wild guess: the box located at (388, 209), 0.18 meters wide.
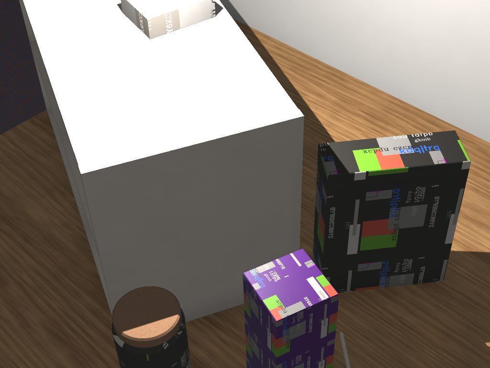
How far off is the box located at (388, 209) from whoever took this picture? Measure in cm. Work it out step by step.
Physical size: about 17.5 cm
Endpoints: (314, 219), (461, 205)
Apparent size = sqrt((461 - 314)^2 + (219 - 205)^2) = 148 px
Focal length: about 760 px
Depth = focal length * physical size / apparent size = 760 * 17.5 / 148 = 89.9 cm
